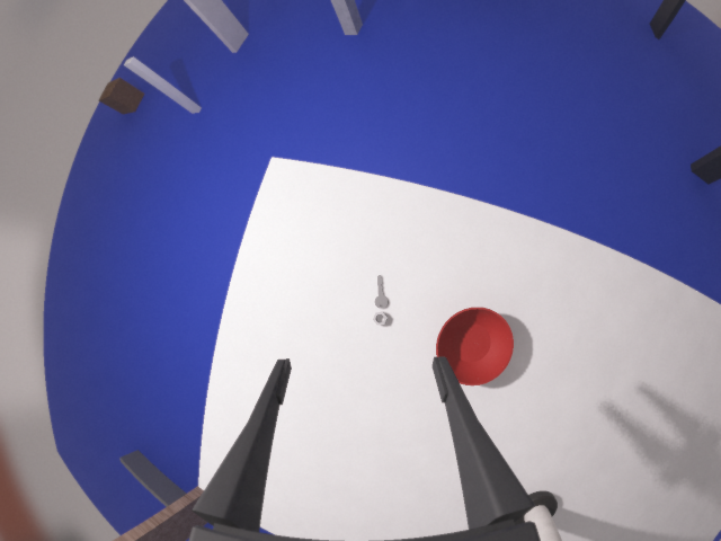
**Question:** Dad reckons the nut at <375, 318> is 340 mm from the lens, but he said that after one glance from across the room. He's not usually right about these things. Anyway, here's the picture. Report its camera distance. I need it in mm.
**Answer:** Depth: 433 millimeters.

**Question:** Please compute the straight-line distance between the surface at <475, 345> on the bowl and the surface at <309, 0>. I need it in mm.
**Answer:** About 2569 millimeters, straight-line.

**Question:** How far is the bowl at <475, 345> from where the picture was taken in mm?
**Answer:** It's about 401 millimeters away.

